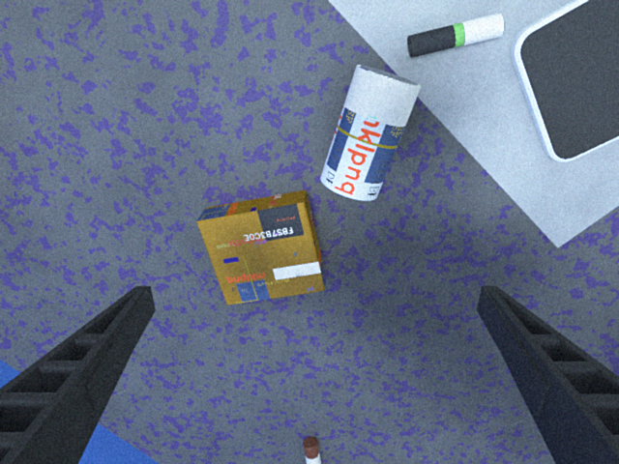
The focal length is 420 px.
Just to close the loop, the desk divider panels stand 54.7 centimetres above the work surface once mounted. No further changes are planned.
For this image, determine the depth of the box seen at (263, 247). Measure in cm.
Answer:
24.7
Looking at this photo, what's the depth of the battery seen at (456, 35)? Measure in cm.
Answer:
20.1
